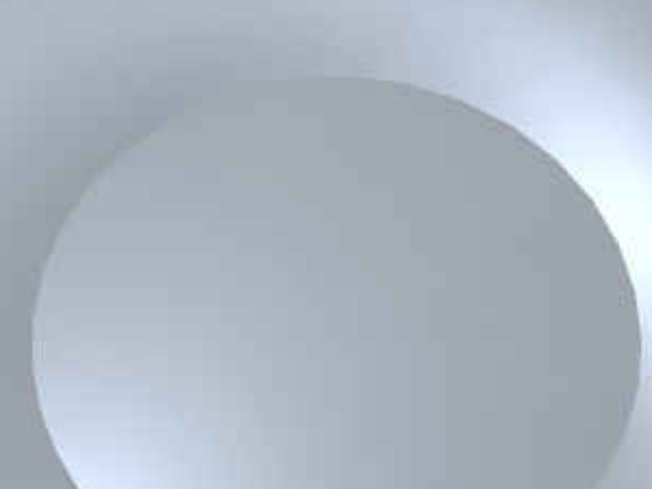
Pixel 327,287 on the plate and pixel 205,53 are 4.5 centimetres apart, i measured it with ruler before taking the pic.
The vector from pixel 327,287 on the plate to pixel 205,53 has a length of 4.5 centimetres.
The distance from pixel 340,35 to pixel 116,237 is 5.1 centimetres.
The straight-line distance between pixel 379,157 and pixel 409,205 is 1 centimetre.
